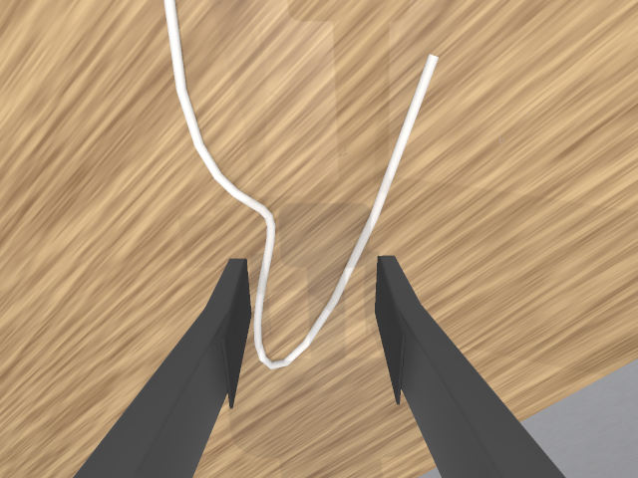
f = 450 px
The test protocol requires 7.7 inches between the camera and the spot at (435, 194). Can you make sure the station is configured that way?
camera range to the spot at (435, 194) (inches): 6.8
